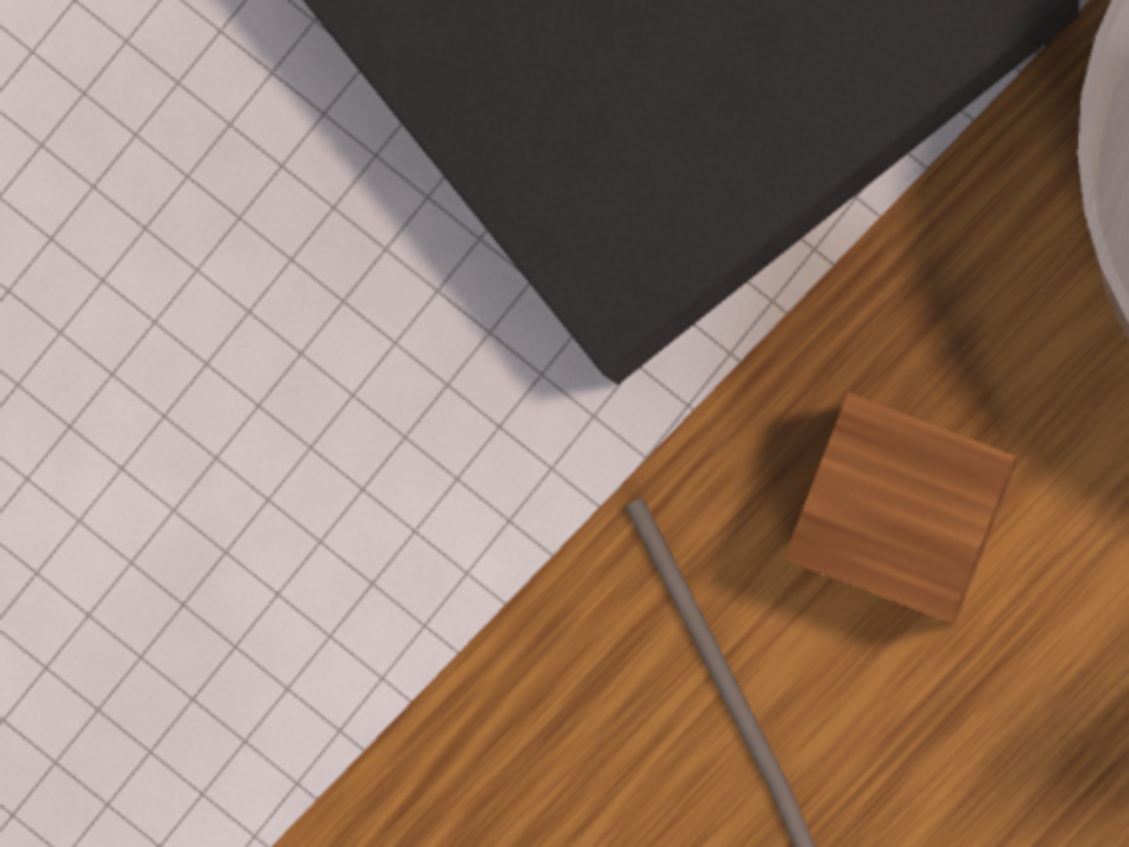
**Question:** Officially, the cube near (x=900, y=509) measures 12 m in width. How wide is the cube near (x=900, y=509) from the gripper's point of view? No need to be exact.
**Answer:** It looks closer to 0.05 m, so I'd double-check that 12 m.

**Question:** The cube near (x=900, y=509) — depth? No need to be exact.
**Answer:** 1.18 m

